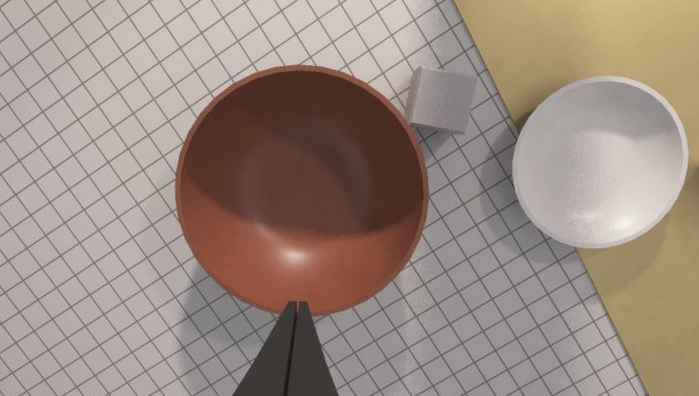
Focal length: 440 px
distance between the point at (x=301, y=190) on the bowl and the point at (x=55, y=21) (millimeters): 192
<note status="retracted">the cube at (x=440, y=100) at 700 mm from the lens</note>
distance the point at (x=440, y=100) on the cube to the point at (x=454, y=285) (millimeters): 128
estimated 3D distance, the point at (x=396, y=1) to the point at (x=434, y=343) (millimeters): 230
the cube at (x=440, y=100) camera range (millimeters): 251
